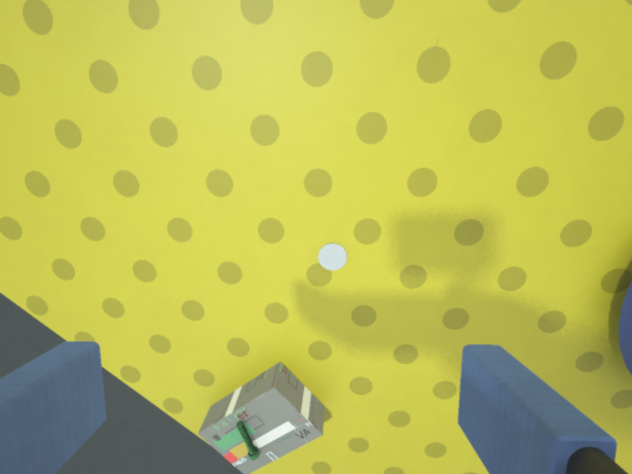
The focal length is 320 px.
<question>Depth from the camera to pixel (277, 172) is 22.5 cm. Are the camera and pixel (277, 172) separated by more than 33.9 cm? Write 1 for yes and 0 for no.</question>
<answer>0</answer>
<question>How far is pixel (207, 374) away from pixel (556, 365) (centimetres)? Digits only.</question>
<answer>29.7</answer>
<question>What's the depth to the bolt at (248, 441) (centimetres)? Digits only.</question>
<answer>26.2</answer>
